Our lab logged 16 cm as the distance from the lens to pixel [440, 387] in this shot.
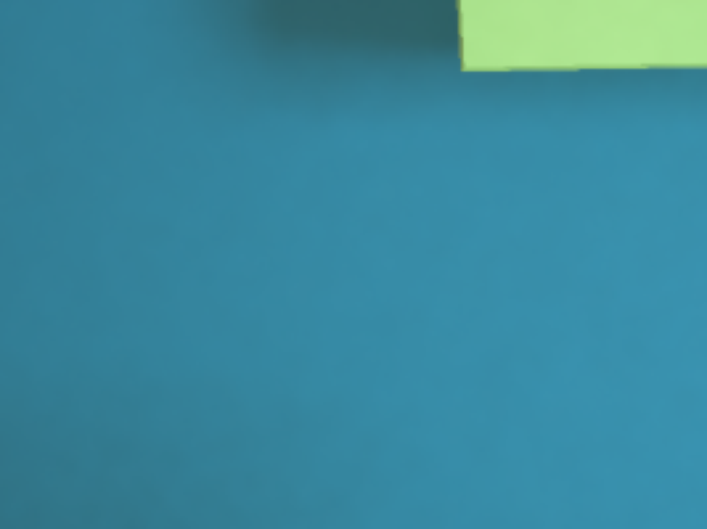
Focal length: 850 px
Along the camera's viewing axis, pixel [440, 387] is 16 cm out.
